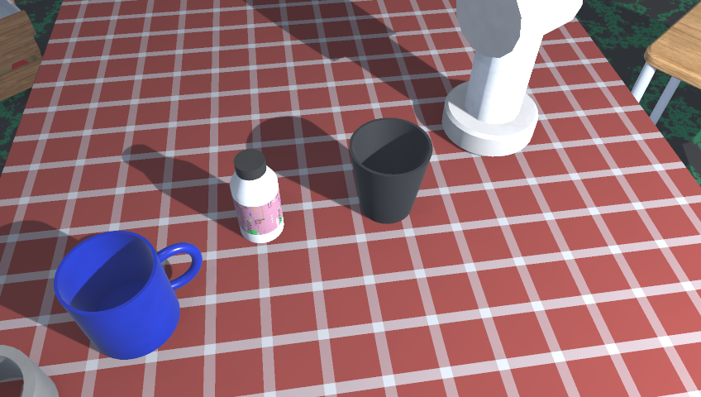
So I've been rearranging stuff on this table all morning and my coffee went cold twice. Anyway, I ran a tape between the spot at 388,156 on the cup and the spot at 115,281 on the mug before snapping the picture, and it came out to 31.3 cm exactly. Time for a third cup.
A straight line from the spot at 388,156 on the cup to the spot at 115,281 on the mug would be 31.3 cm long.
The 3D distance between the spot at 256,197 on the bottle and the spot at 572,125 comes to 43 cm.
